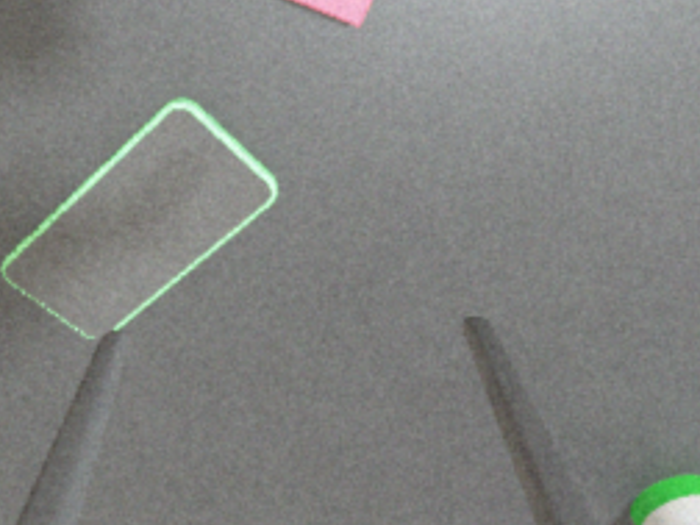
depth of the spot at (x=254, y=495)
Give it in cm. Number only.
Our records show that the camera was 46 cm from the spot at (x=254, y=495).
46

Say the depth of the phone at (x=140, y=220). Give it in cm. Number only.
31.6

